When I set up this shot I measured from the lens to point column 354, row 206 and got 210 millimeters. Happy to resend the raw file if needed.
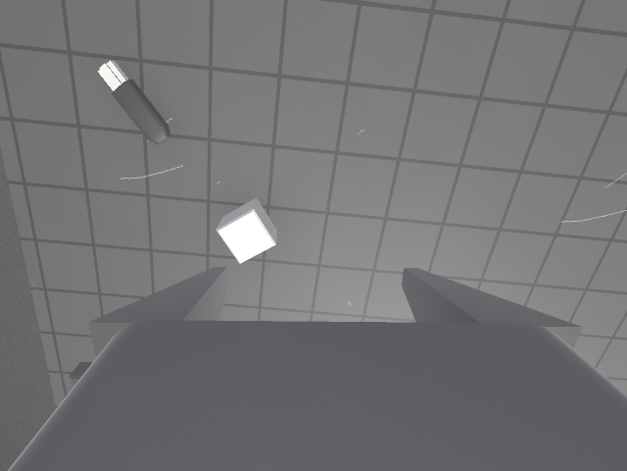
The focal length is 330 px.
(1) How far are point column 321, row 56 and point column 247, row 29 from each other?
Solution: 41 millimeters
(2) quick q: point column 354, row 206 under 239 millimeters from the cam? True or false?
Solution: true
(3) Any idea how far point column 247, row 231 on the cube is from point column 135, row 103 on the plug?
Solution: 89 millimeters
